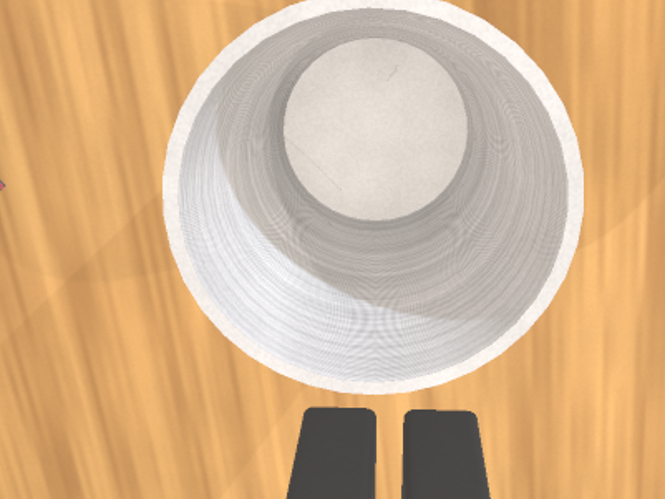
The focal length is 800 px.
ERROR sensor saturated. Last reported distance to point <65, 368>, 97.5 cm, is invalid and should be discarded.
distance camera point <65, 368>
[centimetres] 25.5 cm
